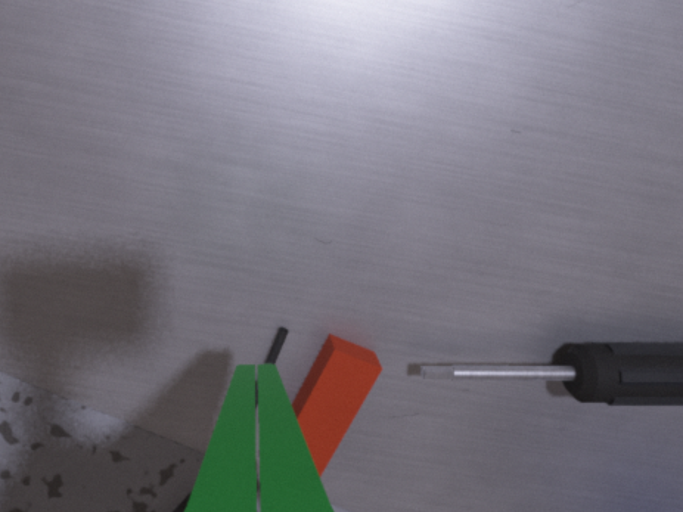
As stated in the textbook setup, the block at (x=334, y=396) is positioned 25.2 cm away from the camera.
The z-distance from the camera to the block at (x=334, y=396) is 25.2 cm.
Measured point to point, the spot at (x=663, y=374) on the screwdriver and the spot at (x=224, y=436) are 19.6 cm apart.
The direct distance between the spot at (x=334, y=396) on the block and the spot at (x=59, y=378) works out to 12.4 cm.
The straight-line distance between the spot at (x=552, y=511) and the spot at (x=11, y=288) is 28.2 cm.
